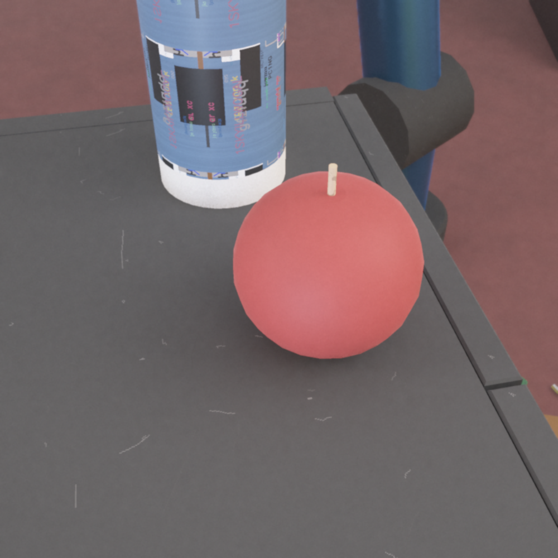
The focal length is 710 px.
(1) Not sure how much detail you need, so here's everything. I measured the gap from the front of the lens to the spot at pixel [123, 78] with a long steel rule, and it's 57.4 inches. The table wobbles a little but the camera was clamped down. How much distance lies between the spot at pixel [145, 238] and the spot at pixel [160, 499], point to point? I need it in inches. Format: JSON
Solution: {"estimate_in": 6.3}
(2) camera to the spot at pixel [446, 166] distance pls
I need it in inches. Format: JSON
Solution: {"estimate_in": 47.9}
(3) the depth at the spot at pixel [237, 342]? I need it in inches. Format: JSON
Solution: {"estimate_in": 13.1}
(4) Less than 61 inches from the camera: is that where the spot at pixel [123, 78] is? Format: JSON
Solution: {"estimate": true}
